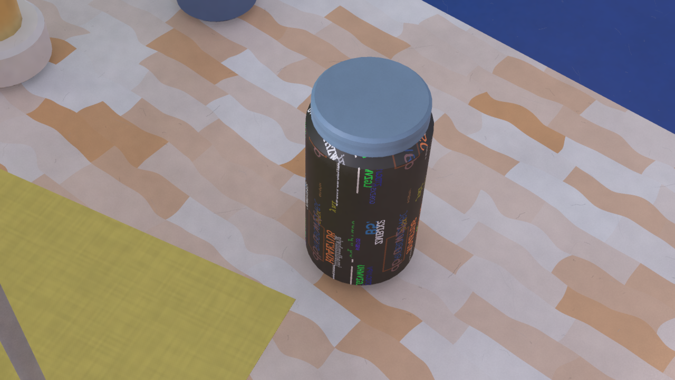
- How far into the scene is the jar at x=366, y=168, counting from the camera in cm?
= 49.5
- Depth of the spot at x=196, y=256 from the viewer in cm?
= 60.2
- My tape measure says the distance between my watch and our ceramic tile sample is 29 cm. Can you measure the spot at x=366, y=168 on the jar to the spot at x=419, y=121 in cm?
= 3.9
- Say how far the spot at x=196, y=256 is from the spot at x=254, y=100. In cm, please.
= 15
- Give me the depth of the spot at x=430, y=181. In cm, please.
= 64.9
